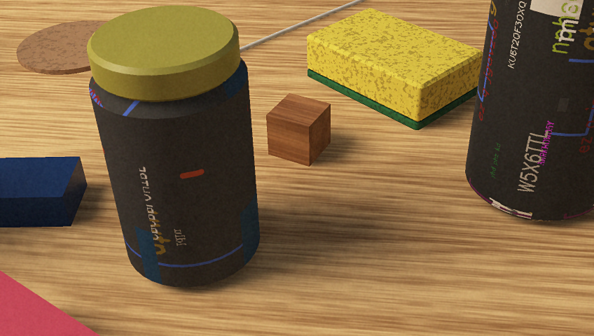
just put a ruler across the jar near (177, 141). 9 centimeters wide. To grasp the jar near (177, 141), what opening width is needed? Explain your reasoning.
Actual size ~ 9.0 cm (as stated)
No estimate is needed, so the answer is 9.0 cm.
